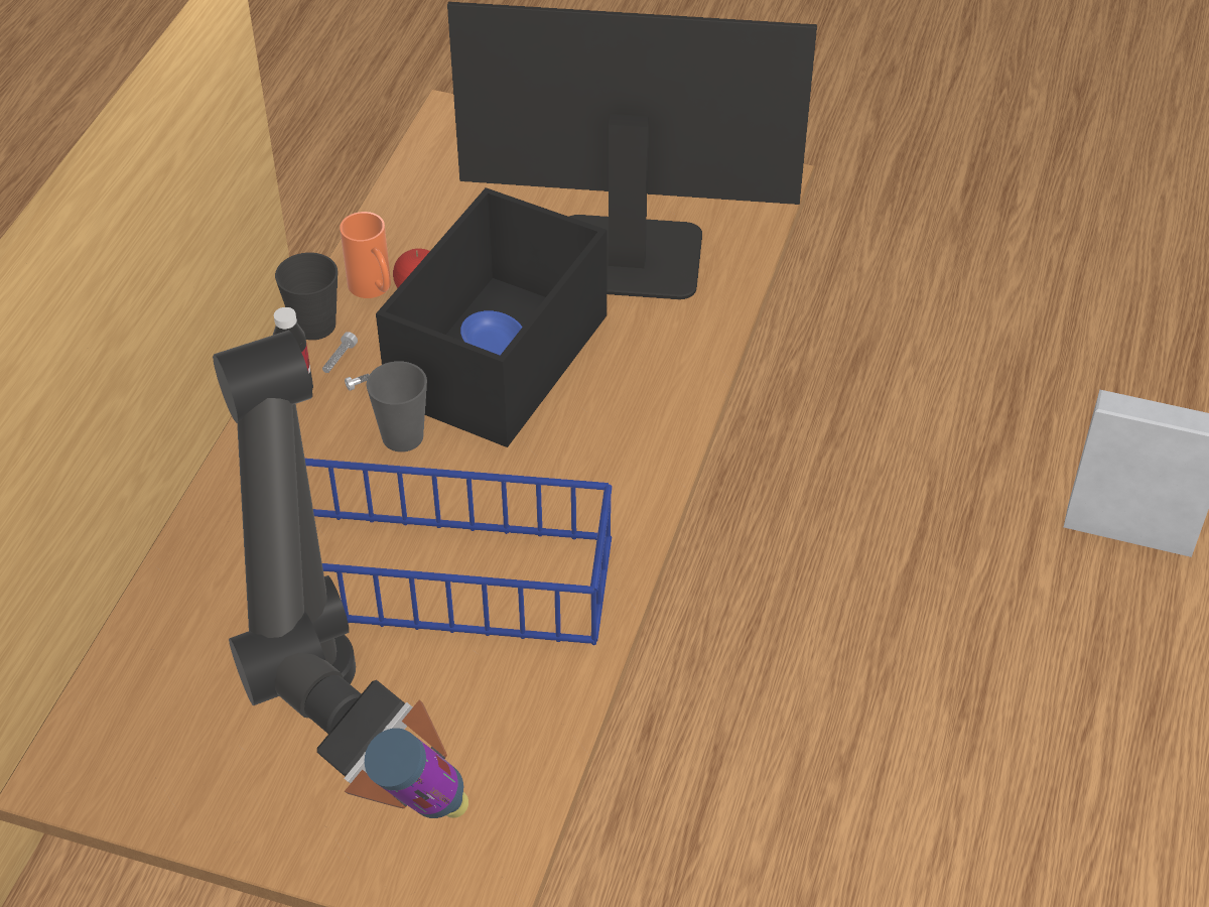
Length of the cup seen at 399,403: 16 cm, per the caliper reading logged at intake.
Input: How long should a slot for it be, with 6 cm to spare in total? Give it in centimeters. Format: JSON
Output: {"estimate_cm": 22}
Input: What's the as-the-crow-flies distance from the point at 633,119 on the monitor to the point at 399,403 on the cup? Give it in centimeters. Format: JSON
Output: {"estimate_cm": 69}
